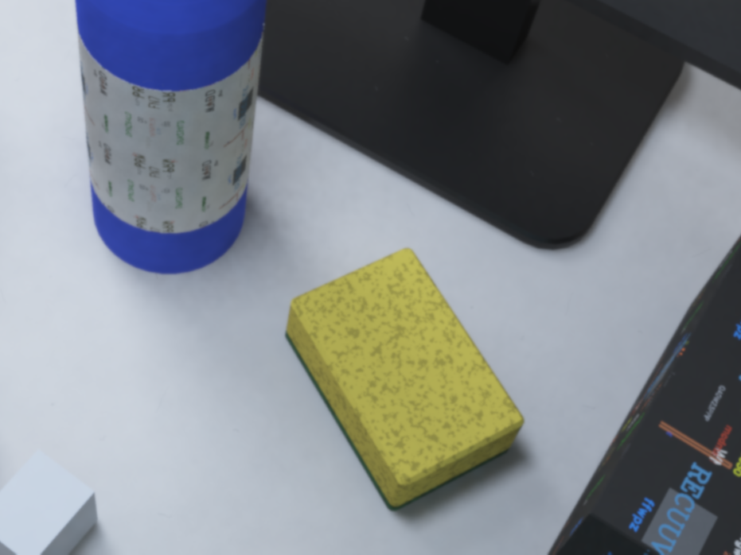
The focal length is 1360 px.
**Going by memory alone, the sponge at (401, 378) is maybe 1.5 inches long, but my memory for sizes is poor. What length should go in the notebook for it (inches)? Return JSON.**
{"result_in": 4.2}

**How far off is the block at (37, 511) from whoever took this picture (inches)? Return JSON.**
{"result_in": 22.2}

